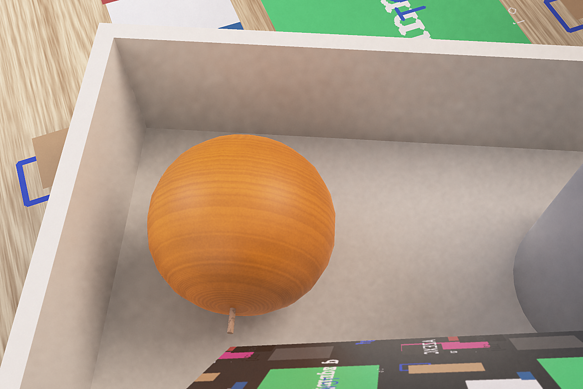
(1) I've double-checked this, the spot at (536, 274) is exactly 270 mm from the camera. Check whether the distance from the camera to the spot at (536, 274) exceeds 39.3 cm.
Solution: nope
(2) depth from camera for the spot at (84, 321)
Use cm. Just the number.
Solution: 26.1
